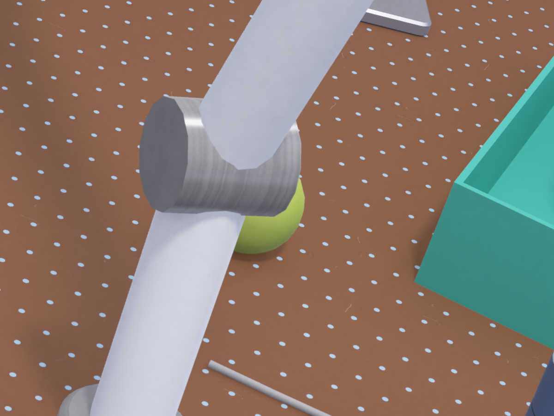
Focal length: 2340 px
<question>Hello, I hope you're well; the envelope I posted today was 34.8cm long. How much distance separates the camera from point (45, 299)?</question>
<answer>About 131.2cm</answer>
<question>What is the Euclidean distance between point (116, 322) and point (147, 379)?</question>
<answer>About 17.6cm</answer>
